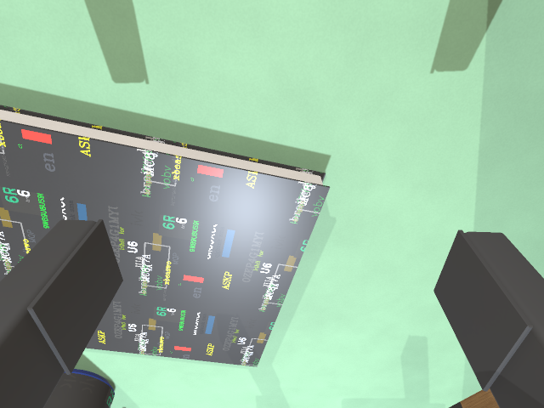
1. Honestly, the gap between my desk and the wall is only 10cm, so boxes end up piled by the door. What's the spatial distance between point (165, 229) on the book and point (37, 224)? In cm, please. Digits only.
5.6
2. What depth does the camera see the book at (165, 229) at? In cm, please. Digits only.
14.8
